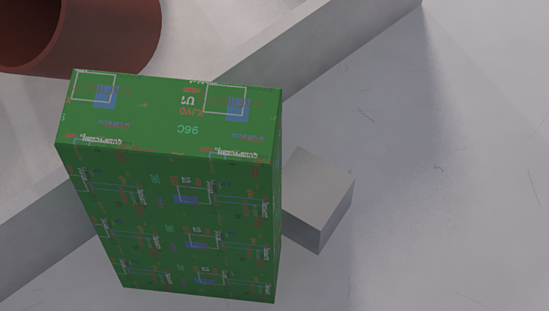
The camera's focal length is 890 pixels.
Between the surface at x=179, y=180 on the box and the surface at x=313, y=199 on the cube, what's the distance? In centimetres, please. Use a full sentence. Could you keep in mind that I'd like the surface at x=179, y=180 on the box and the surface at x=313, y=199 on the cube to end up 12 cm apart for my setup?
The segment joining the surface at x=179, y=180 on the box and the surface at x=313, y=199 on the cube has a length of 13.5 cm.

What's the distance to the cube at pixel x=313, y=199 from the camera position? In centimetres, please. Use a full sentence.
The cube at pixel x=313, y=199 is at a depth of 48 cm.

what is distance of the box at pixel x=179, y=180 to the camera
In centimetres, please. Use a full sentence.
Seen from the camera, the box at pixel x=179, y=180 lies at a depth of 36 cm.

